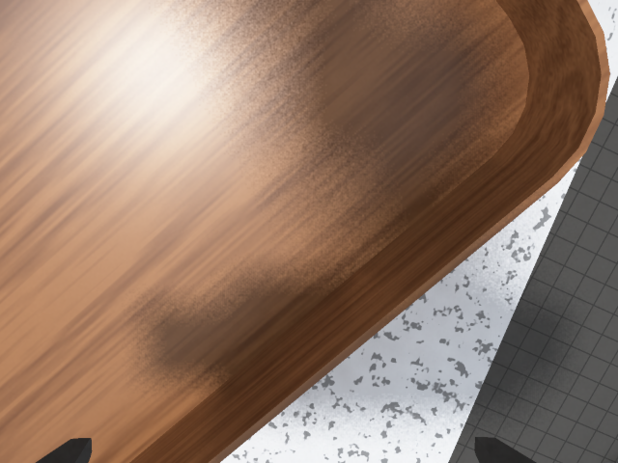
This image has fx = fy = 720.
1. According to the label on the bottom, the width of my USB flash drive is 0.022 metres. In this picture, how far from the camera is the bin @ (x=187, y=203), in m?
Looks like 0.25 metres.
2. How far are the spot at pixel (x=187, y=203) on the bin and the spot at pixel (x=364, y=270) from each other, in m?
Estimated: 0.067 metres.
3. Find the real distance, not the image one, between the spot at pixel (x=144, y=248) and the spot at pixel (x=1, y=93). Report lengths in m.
Just about 0.071 metres.
